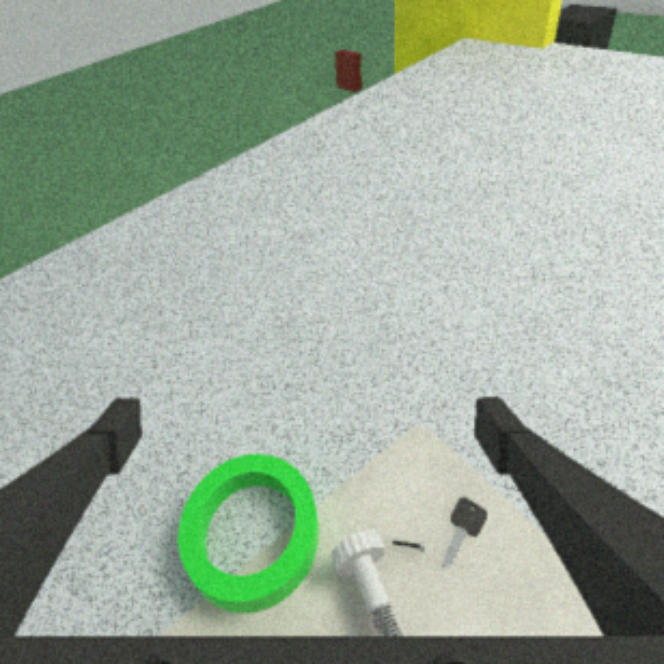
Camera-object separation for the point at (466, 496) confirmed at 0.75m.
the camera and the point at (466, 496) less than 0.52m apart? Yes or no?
no
